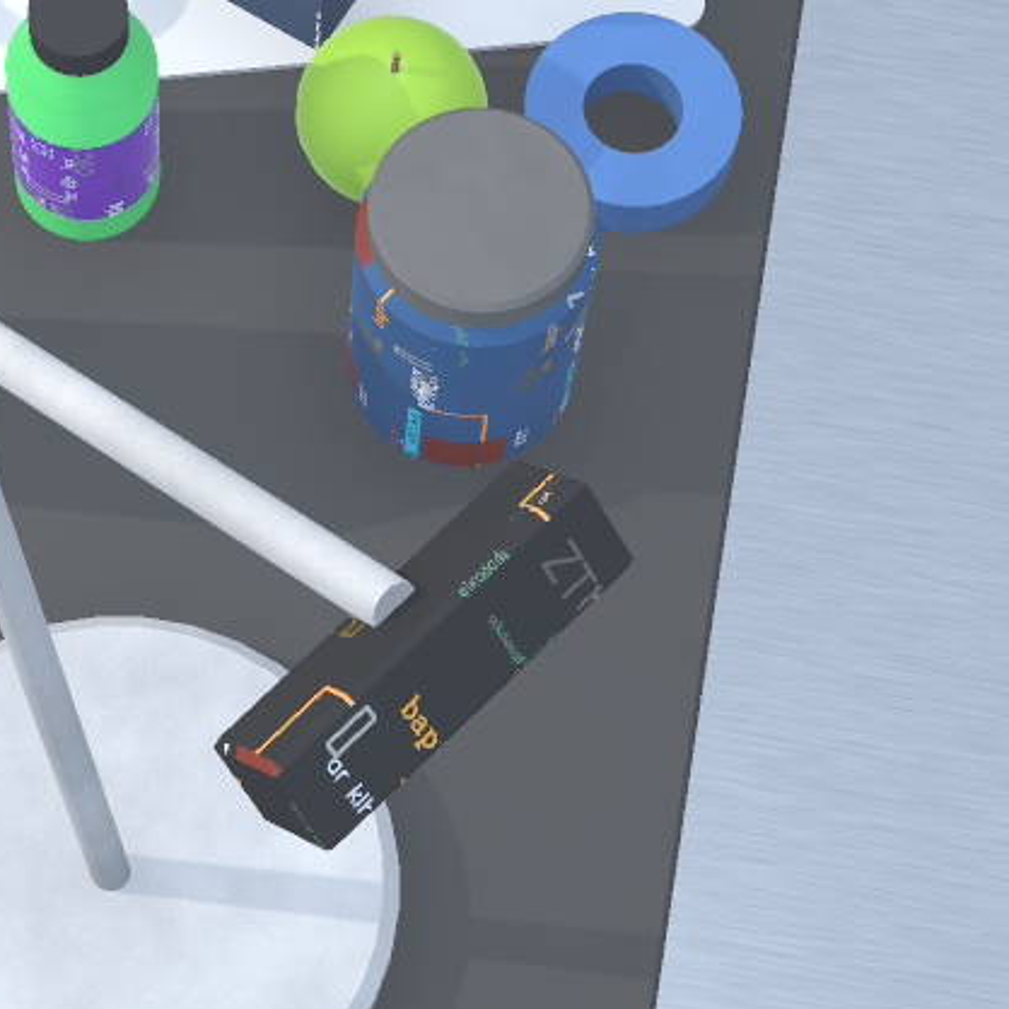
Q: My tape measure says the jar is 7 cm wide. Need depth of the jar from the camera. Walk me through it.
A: True size = 7.0 cm, as given
Edges: (353, 273), (588, 300)
Size in pixels = √((588 − 353)² + (300 − 273)²) = 237 px
Focal length ≈ 4310 px
Depth = focal length × true size ÷ size in pixels = 4310 × 7.0 ÷ 237 = 127.3 cm
